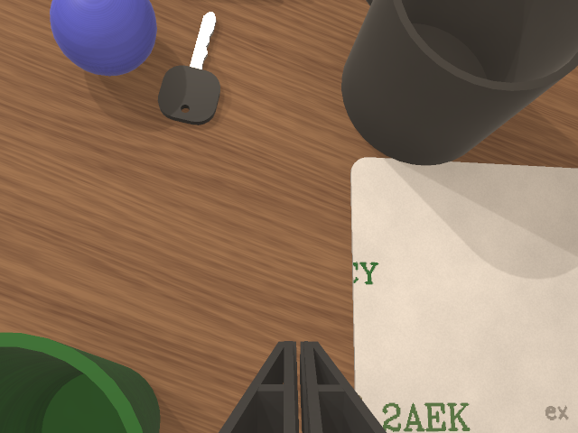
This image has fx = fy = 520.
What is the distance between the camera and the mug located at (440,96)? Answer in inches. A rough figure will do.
7 inches.
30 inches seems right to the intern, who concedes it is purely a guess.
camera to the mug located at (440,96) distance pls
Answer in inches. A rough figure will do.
7 inches.
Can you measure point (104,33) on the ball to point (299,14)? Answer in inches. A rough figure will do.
4 inches.
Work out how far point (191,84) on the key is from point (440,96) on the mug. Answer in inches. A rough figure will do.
4 inches.
